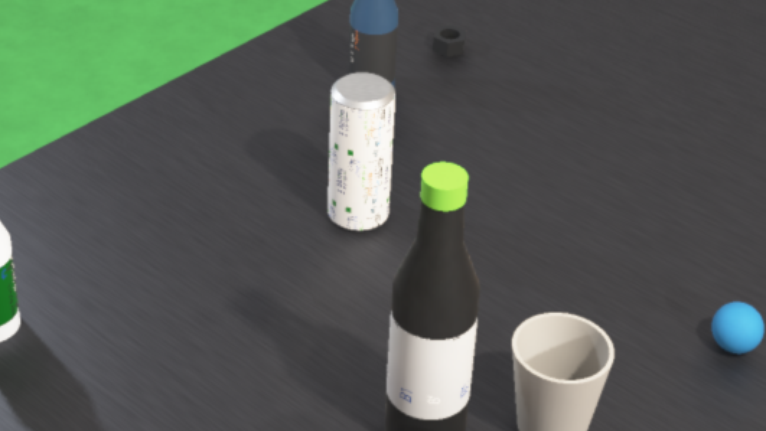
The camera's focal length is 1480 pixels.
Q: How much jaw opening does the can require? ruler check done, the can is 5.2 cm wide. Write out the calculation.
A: Actual size ≈ 5.2 cm, as given
Answer: 5.2 cm
